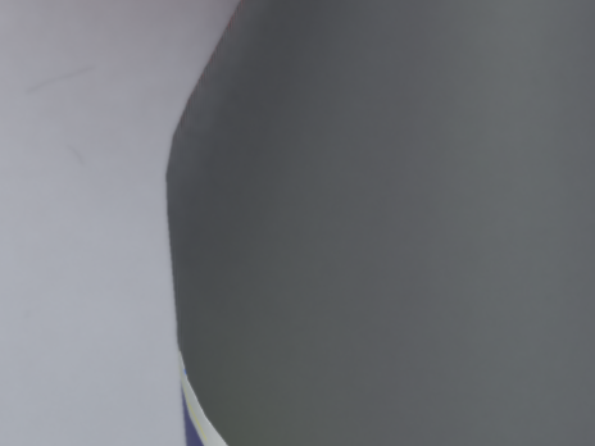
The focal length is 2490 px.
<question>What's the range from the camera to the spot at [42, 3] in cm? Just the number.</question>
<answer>45.8</answer>
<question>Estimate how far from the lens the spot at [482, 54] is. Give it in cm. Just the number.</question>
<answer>21.7</answer>
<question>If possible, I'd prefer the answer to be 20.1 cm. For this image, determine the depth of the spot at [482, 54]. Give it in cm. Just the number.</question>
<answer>21.7</answer>
